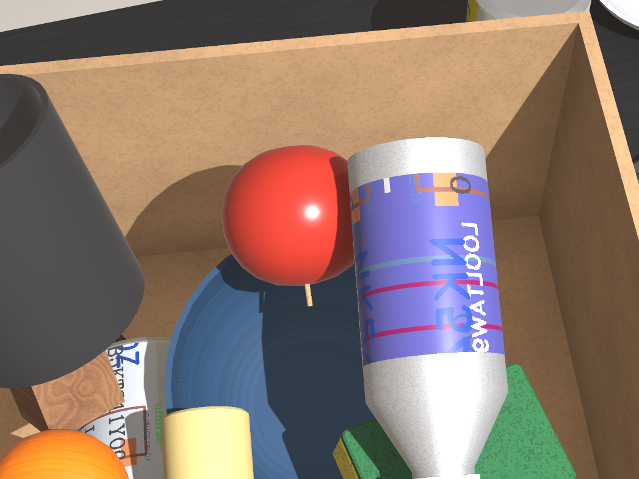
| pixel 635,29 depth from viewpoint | 83.4 centimetres |
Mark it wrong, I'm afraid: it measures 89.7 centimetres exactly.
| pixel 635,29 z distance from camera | 89.7 centimetres |
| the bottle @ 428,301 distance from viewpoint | 56.5 centimetres |
